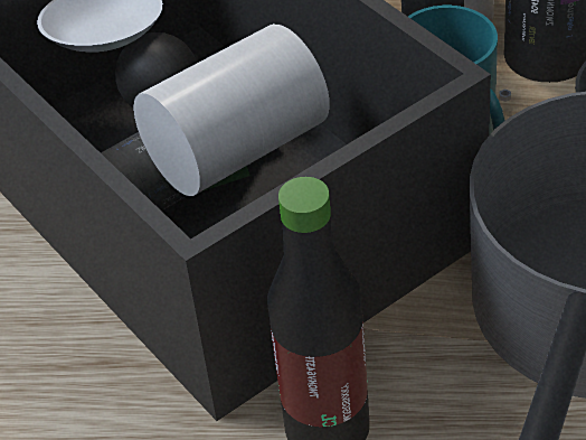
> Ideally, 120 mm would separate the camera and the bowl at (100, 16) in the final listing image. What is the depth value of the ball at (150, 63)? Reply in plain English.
Roughly 1152 mm.
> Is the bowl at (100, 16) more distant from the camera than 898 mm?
yes
